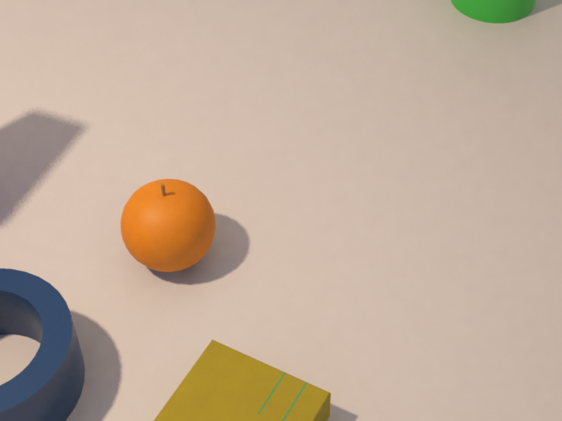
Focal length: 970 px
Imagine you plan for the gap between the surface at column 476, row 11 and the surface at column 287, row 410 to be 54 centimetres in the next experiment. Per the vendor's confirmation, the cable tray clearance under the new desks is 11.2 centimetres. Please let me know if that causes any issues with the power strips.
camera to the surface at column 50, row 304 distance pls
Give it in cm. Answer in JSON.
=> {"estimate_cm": 60.7}
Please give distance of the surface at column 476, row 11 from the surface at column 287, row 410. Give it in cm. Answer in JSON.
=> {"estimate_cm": 46}
